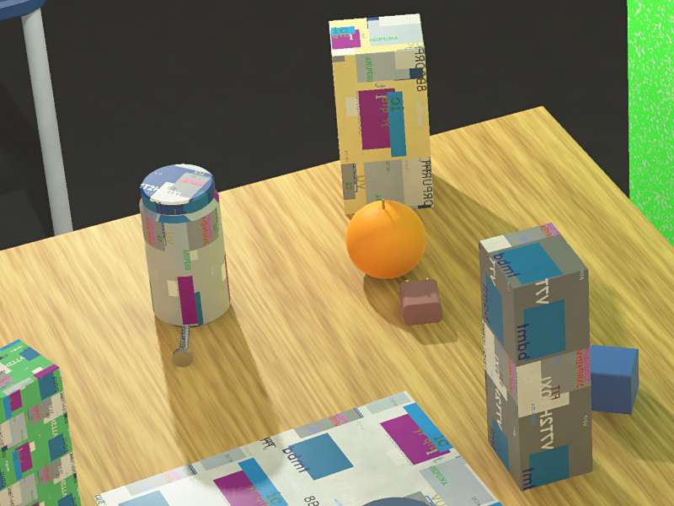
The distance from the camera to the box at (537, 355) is 224 cm.
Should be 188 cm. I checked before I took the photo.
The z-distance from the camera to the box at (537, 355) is 188 cm.
